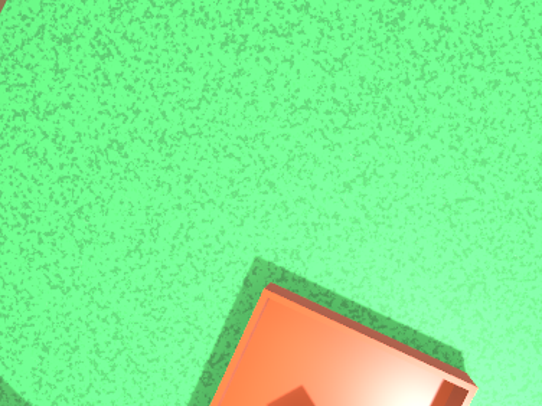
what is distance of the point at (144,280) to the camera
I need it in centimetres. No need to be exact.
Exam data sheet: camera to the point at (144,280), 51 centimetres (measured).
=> The camera is separated from the point at (144,280) by 51 centimetres.
